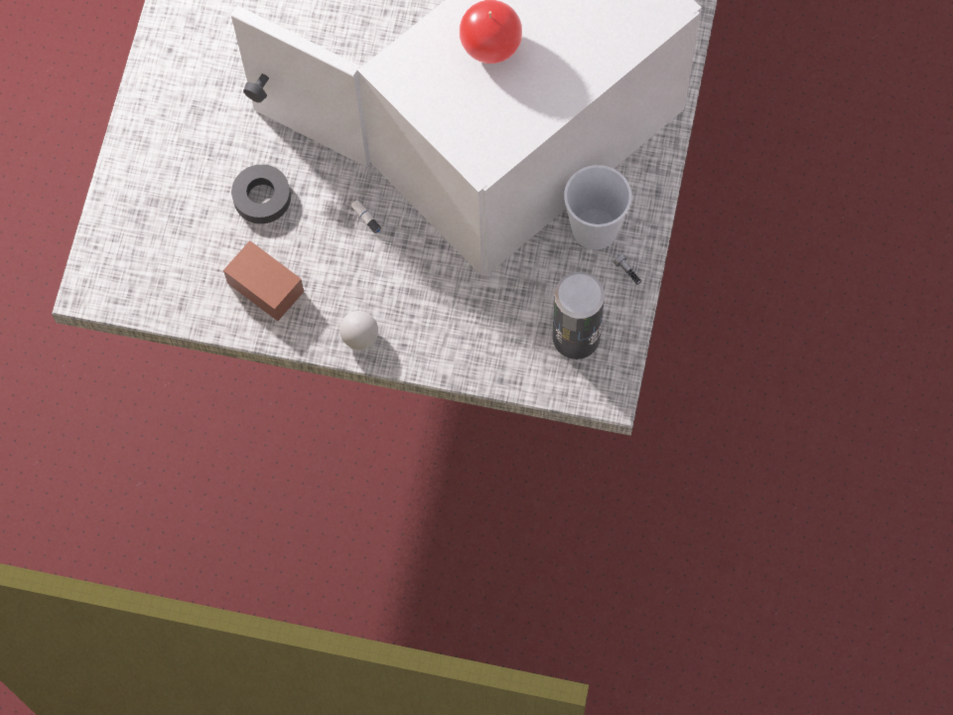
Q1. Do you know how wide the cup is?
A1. 0.07 metres

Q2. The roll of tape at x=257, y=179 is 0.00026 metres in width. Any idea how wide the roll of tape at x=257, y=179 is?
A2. I think there's been a mix-up: it looks like 0.07 metres, not 0.00026 metres.

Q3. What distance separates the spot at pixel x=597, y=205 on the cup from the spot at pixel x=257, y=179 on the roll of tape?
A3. 0.39 metres

